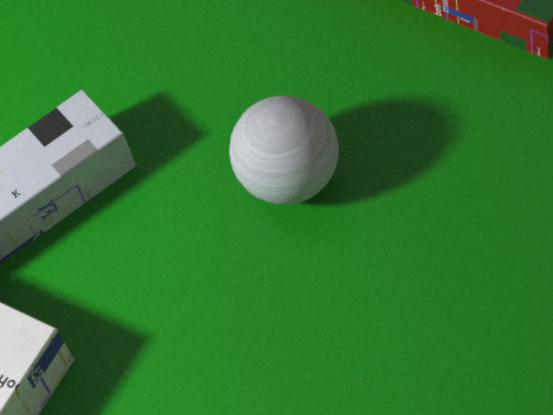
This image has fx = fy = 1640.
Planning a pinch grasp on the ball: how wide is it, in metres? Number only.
0.061
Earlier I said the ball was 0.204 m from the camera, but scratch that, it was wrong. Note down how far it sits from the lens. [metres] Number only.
0.912
